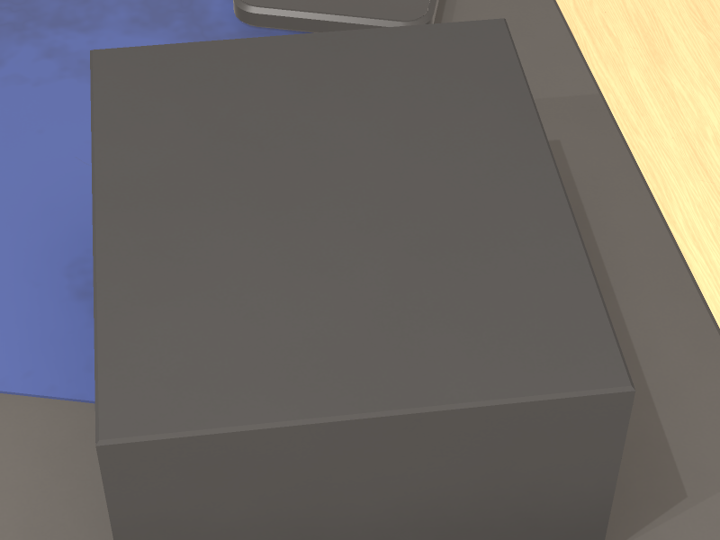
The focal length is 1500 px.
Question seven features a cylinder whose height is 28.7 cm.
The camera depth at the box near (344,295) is 33.2 cm.
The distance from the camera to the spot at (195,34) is 50.2 cm.
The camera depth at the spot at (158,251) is 34.1 cm.
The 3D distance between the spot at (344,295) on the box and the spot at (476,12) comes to 21 cm.
